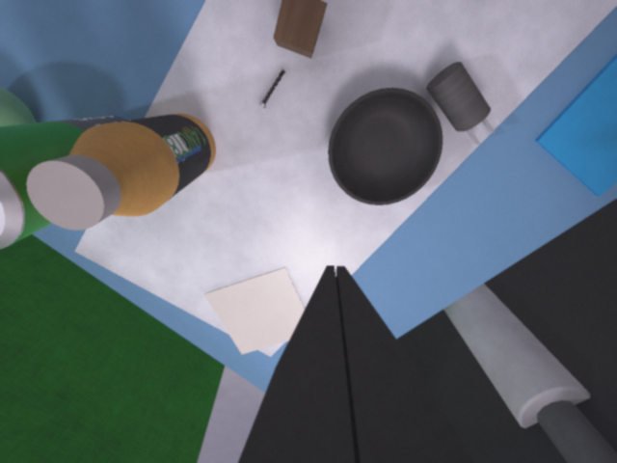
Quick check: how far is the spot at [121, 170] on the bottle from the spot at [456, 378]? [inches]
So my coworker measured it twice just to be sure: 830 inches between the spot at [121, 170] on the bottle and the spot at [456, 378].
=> It looks closer to 21.6 inches, so I'd double-check that 830 inches.
